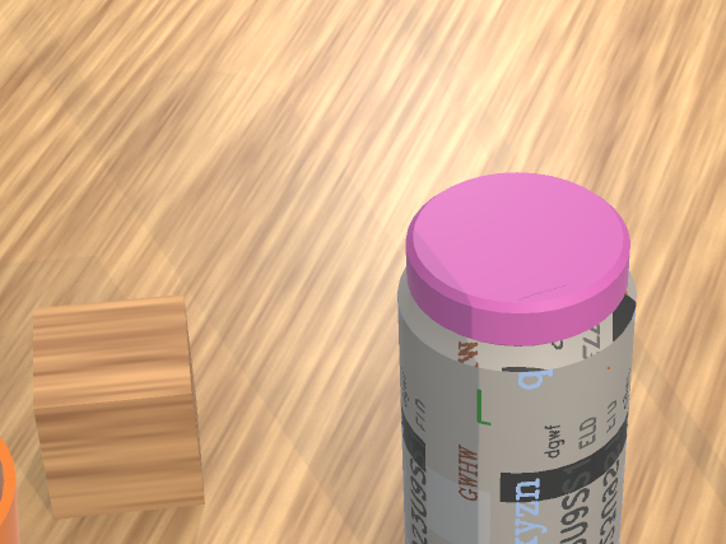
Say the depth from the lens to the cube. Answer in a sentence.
The range from the camera to the cube is 26.4 inches.
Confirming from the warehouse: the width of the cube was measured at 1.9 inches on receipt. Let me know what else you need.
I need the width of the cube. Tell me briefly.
The width of the cube is 1.9 inches.
